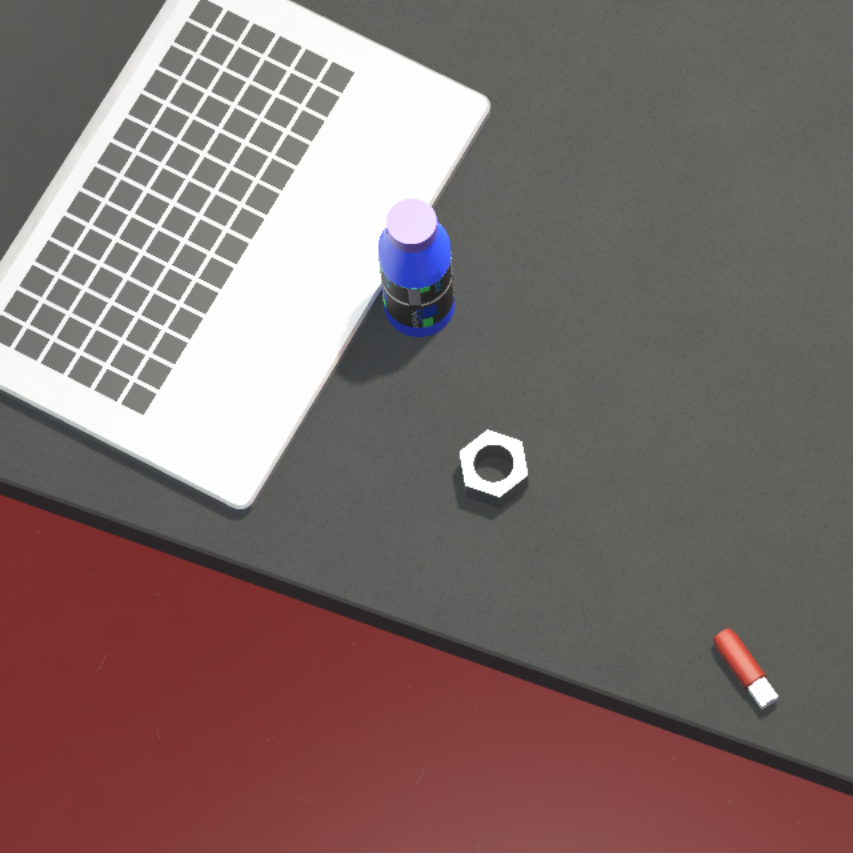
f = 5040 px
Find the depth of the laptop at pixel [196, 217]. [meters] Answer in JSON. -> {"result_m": 3.13}
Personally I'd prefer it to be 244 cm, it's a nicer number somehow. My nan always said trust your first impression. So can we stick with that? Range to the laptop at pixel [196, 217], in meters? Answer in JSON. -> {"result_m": 3.13}
